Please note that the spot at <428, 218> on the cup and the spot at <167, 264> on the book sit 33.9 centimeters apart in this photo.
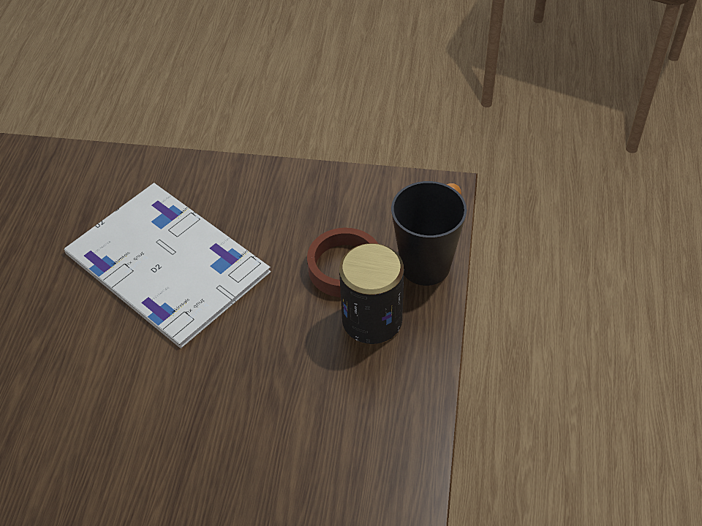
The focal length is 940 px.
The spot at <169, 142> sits 236.2 centimeters from the camera.
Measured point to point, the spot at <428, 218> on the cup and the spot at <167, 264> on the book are 33.9 centimeters apart.
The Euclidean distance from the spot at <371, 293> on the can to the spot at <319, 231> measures 22.2 centimeters.
